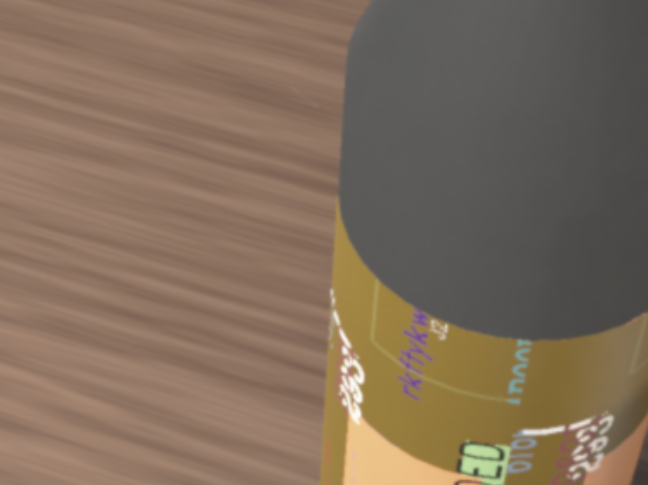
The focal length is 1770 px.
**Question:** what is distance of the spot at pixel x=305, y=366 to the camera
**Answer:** About 52.9 cm

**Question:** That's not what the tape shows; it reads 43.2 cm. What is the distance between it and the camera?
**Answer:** 43.2 cm

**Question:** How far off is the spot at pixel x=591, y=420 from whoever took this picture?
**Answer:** About 30.3 cm

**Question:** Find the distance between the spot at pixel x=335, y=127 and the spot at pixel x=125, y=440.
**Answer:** About 11.8 cm

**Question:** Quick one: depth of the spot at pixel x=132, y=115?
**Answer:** About 48.9 cm

